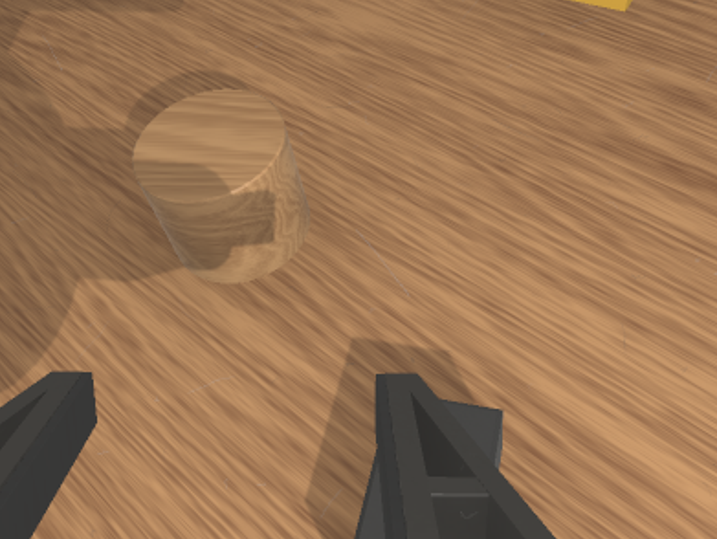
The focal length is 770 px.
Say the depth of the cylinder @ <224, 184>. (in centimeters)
Depth: 22.8 centimetres.
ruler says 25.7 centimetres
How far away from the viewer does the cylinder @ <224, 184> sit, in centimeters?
According to the information above, 25.7 centimetres.
